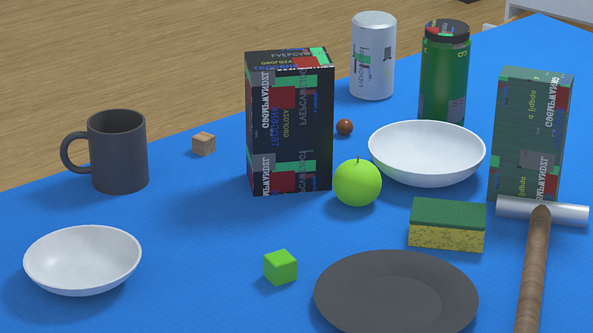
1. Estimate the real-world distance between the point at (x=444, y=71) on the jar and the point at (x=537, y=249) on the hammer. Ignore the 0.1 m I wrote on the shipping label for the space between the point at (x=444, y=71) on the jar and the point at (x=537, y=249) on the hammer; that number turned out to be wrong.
0.3 m
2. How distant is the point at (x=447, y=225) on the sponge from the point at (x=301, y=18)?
2.4 m
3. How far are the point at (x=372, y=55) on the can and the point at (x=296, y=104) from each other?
0.3 m
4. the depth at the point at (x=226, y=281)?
1.3 m
